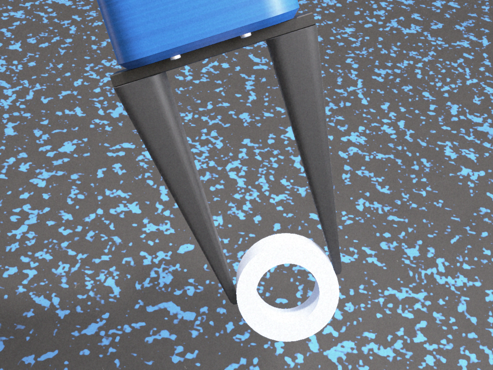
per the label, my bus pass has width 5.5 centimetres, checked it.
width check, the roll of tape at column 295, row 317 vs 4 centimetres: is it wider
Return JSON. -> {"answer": true}
